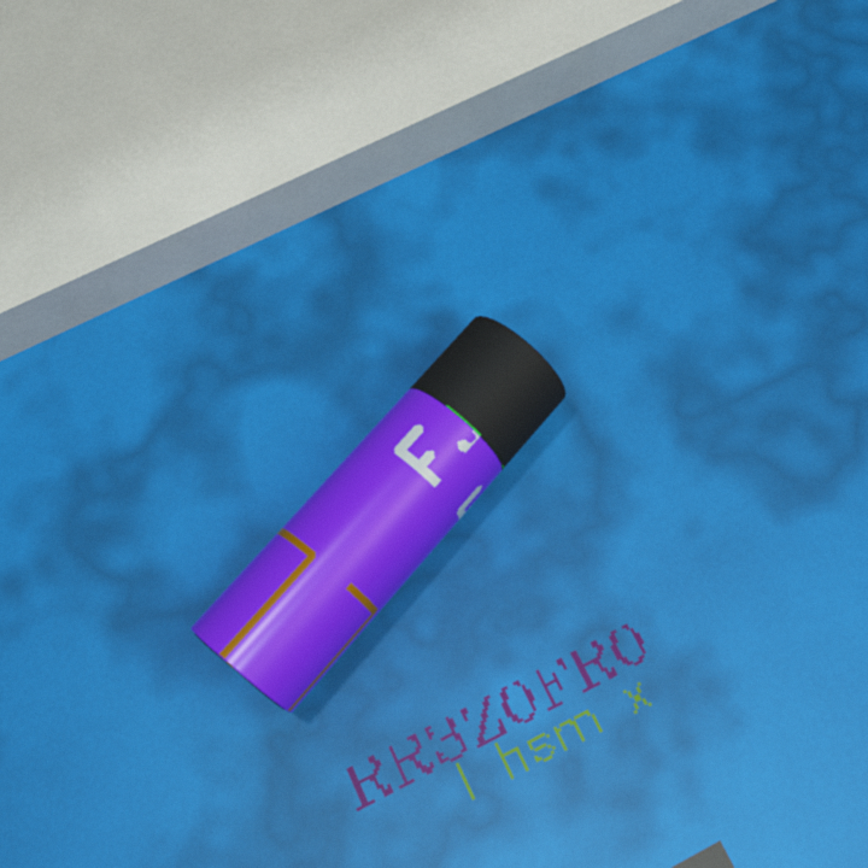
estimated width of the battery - 2 centimetres
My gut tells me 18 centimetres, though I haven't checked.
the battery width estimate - 2 centimetres
